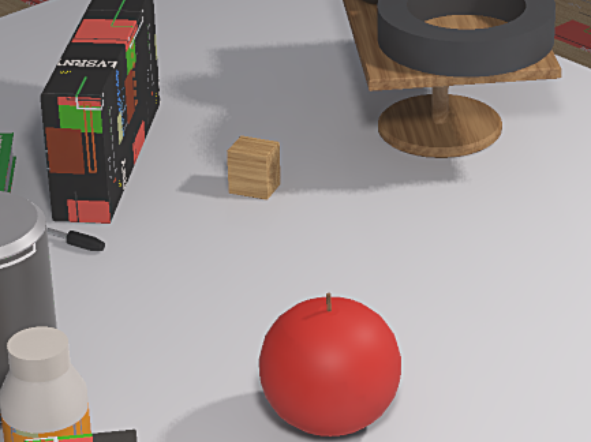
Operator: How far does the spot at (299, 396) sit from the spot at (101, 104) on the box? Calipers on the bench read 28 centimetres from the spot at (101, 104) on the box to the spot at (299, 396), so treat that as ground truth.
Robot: It comes to 28 centimetres.
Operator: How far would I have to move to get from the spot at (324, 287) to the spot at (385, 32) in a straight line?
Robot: It comes to 17.5 centimetres.
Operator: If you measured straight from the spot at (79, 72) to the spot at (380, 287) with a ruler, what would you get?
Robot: It comes to 23.3 centimetres.
